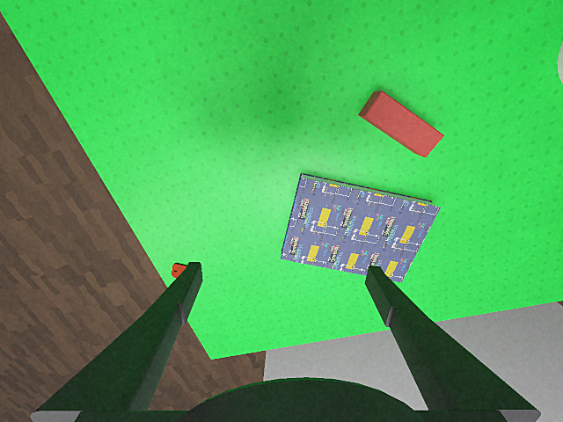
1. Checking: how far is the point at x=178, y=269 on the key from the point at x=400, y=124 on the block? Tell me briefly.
My estimate is 0.35 m.
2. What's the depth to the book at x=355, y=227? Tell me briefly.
Approximately 0.309 m.
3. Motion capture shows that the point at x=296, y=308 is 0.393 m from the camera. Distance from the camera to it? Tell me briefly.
It's 0.393 m.
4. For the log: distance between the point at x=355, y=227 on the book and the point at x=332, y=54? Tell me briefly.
0.194 m
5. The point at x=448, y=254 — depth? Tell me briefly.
0.342 m from the camera.
